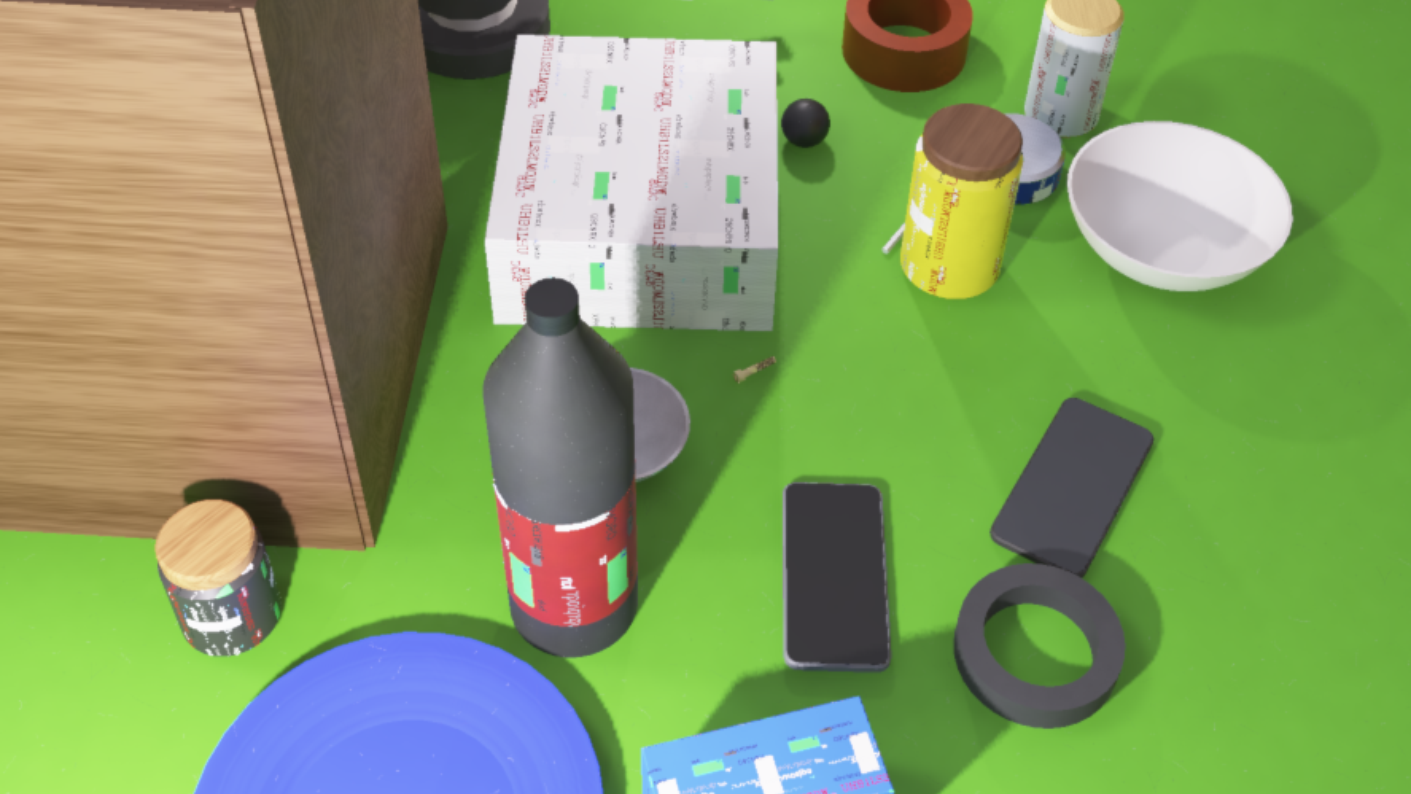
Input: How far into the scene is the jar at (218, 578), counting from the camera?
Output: 1.049 m
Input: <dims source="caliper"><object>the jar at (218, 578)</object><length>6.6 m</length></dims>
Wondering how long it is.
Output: 6.6 m can't be right. It looks like about 0.105 m.
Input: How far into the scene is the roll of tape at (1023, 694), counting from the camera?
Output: 1.079 m
